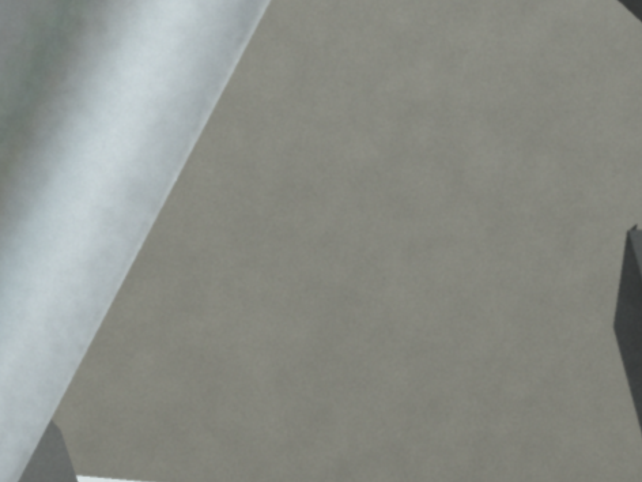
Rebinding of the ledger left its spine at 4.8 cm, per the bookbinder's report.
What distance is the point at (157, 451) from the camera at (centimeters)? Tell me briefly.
The range from the camera to the point at (157, 451) is 333.1 cm.
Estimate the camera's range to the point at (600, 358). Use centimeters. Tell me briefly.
Relative to the camera, the point at (600, 358) sits at a depth of 351.7 cm.
